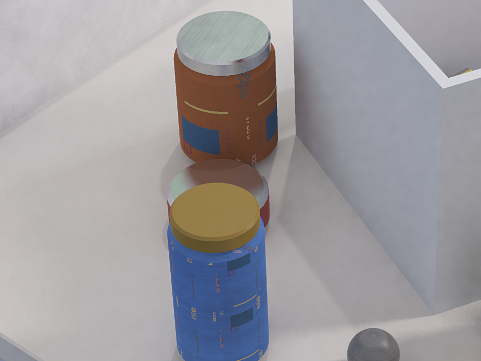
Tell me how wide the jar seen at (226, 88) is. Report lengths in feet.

0.3 ft.

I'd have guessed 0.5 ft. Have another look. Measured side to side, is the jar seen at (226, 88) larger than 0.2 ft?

Yep.

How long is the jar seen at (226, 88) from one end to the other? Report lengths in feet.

0.4 ft.

